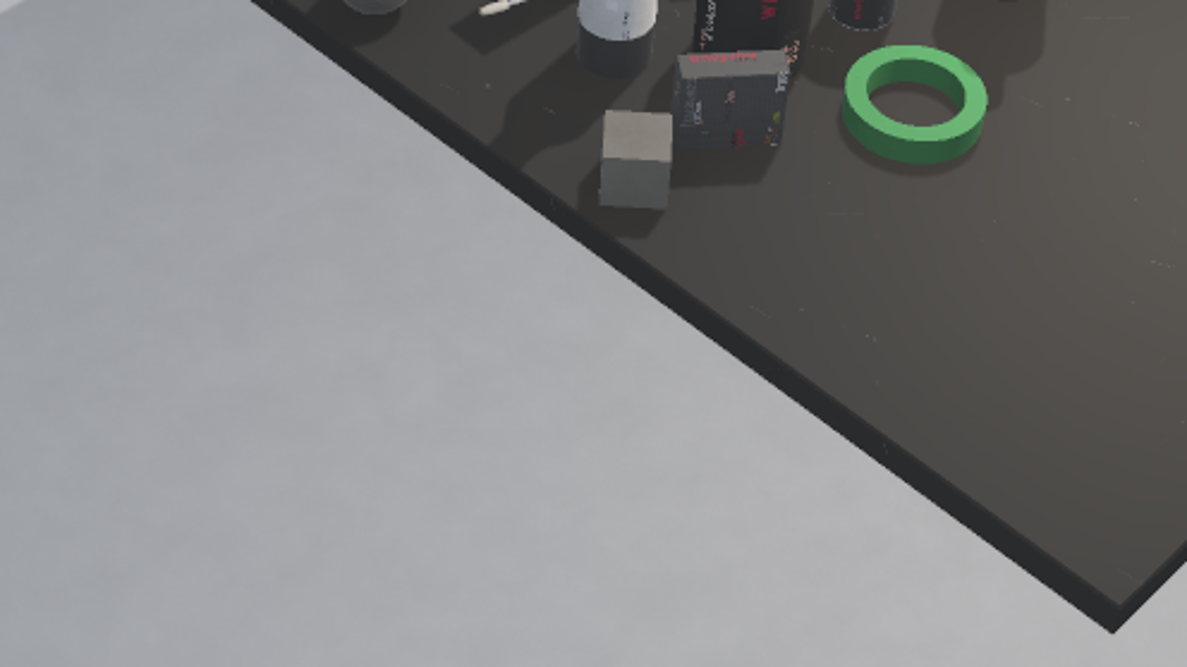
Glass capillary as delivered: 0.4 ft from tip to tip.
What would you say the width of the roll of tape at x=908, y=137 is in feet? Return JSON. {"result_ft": 0.4}
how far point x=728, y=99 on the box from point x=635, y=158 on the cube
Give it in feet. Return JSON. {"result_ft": 0.3}
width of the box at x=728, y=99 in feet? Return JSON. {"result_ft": 0.3}
